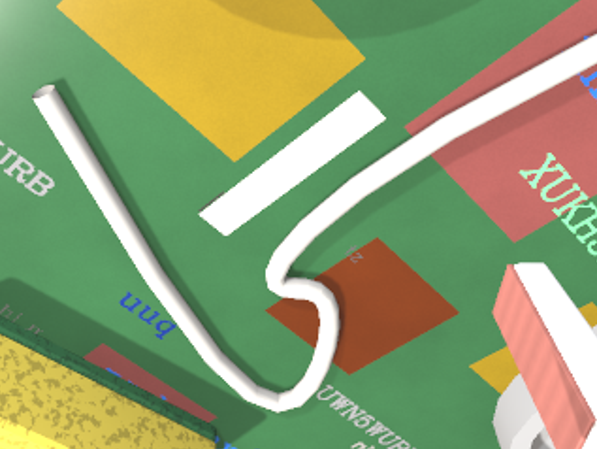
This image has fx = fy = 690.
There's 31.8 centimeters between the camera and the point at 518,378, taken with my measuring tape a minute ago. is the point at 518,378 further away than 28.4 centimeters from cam yes
